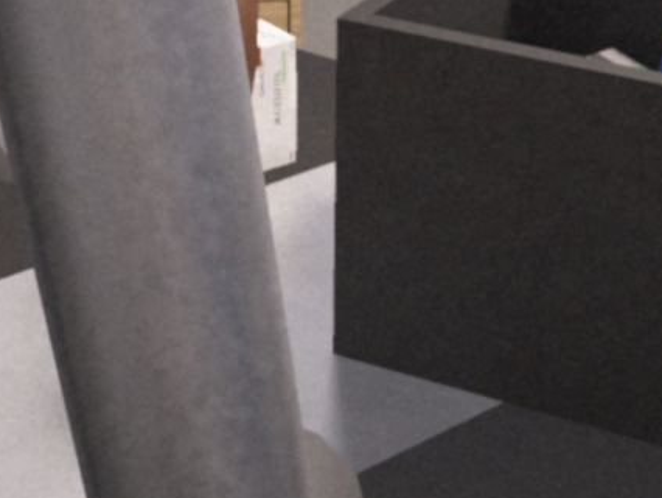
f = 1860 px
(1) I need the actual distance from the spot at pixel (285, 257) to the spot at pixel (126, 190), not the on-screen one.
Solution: 20.4 in
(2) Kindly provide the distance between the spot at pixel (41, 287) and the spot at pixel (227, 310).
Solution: 2 in
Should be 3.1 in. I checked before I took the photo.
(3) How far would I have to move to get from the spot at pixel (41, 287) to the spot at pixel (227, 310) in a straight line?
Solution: 3.1 in
